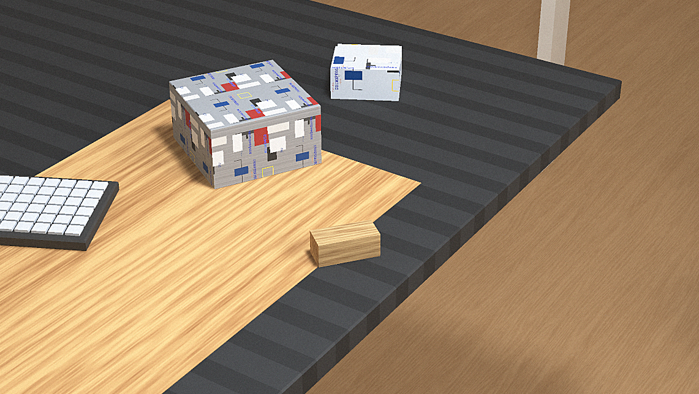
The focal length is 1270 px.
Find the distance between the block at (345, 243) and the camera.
Approximately 1.35 m

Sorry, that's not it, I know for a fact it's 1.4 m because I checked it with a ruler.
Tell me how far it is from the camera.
1.4 m

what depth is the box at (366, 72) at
Approximately 1.73 m

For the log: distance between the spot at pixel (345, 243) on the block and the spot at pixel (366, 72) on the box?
Approximately 0.4 m

